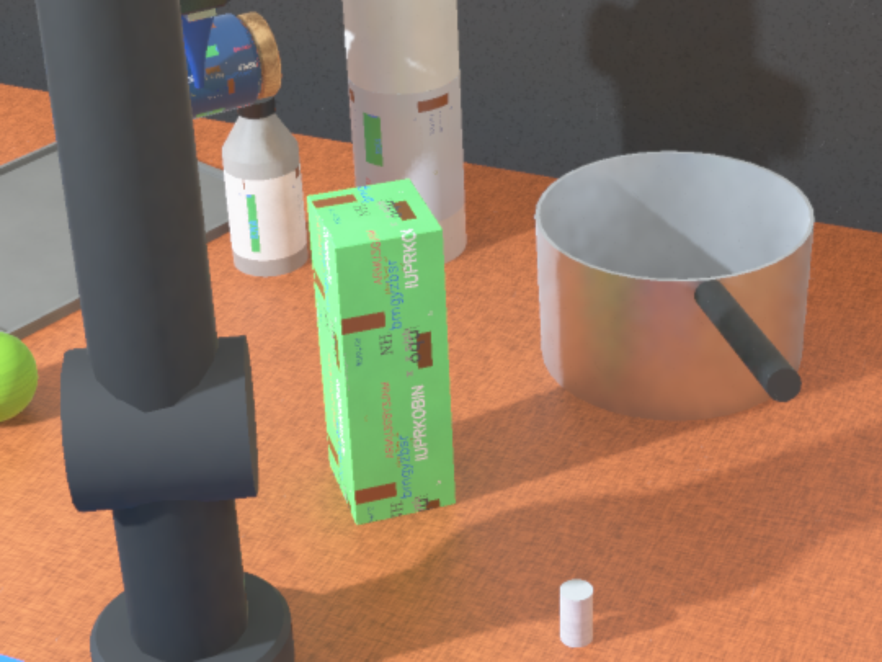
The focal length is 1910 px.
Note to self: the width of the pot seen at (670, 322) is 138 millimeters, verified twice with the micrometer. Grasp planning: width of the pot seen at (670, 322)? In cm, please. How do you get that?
Real span = 13.8 cm, as given
No estimate is needed, so the answer is 13.8 cm.
